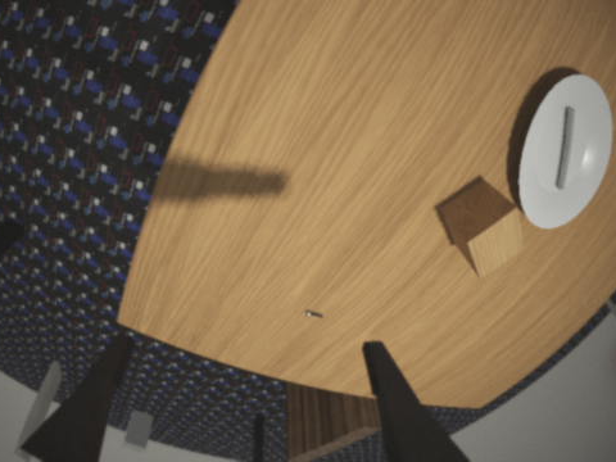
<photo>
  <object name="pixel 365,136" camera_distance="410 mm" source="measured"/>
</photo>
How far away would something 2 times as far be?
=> 820 mm.
